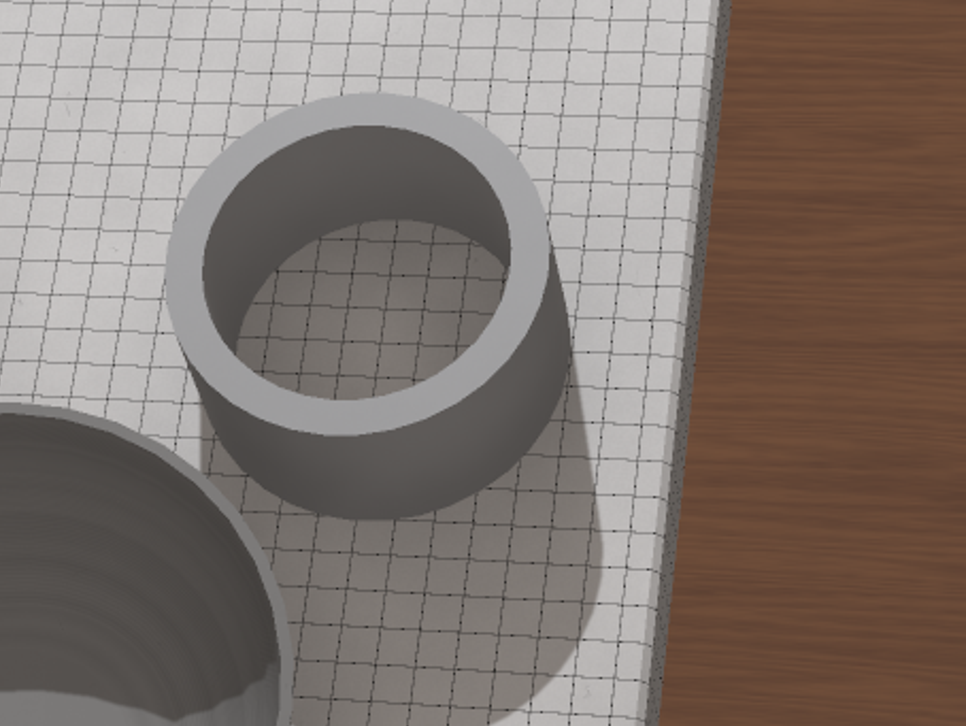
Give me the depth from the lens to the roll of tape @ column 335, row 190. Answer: 110.8 cm
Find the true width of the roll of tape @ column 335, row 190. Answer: 9.3 cm
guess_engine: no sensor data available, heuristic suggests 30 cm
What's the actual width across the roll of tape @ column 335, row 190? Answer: 9.3 cm
